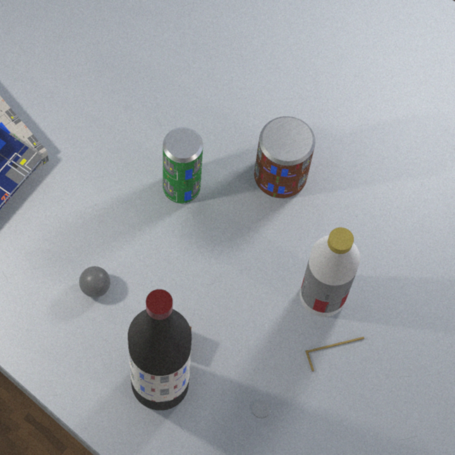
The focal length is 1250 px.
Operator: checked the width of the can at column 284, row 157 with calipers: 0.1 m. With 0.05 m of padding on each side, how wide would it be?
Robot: 0.2 m
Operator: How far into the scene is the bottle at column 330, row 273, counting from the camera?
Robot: 2.1 m
